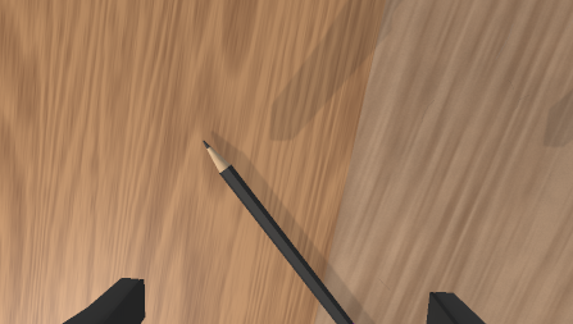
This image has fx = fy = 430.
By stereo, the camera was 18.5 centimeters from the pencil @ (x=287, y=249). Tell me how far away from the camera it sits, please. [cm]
18.5 centimeters
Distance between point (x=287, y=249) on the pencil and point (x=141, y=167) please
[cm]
7.3 centimeters
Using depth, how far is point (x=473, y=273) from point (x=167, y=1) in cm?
17.6 centimeters
